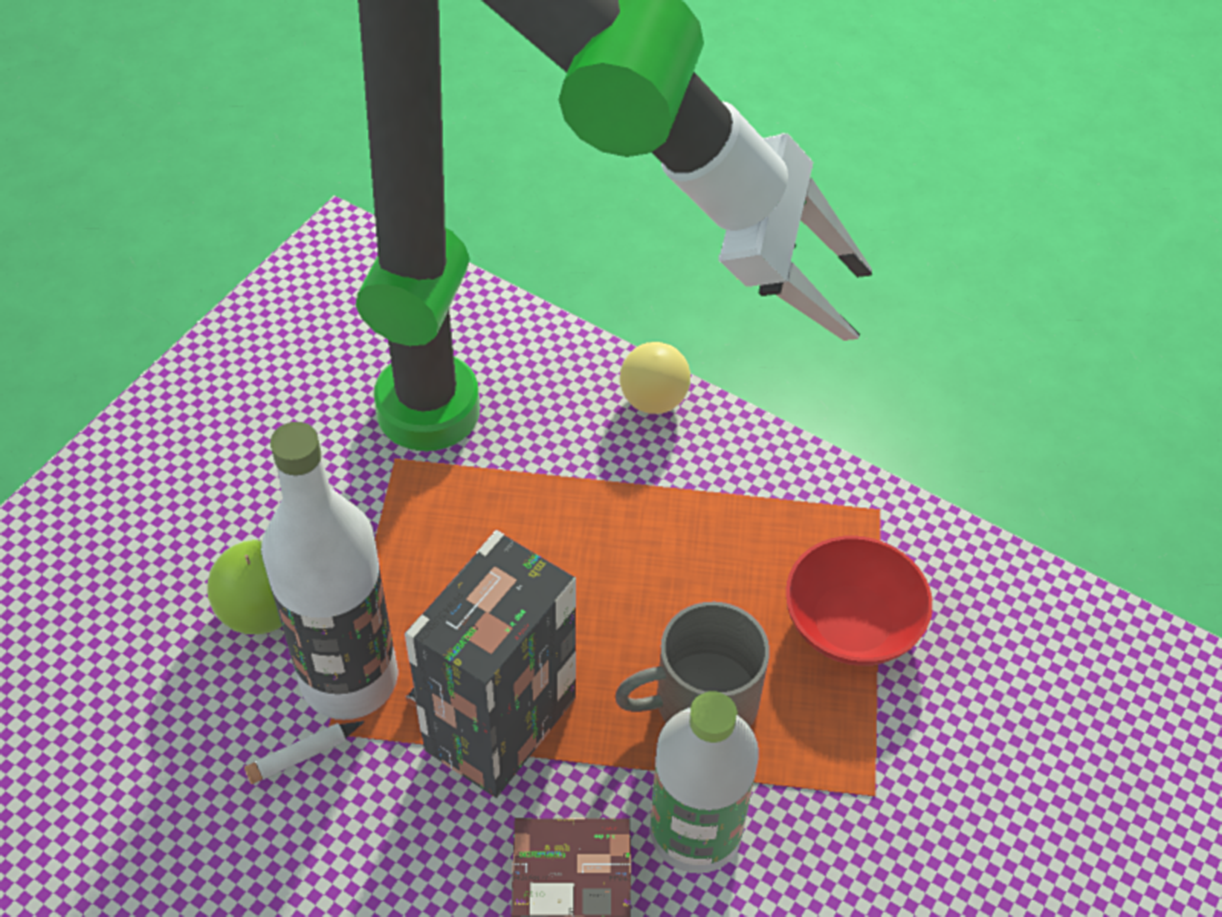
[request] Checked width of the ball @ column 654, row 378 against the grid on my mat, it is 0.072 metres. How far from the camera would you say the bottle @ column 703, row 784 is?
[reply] 1.282 metres
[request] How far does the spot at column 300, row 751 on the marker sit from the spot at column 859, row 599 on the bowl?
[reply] 0.556 metres
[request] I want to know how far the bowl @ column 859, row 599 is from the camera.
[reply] 1.575 metres
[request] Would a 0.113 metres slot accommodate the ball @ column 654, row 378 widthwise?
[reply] yes
